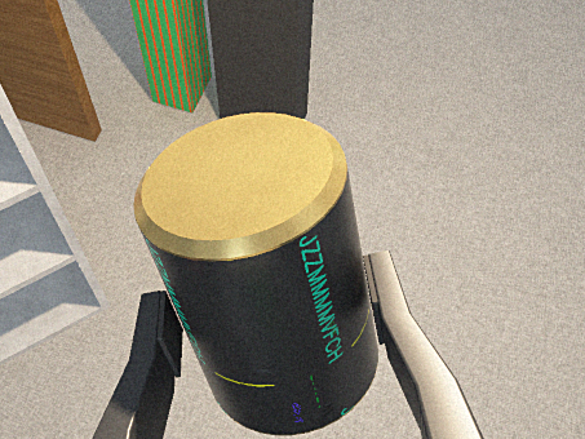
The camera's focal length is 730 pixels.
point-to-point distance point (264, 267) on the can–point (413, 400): 63 mm
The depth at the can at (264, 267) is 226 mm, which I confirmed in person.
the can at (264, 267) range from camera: 226 mm
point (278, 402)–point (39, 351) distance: 1320 mm
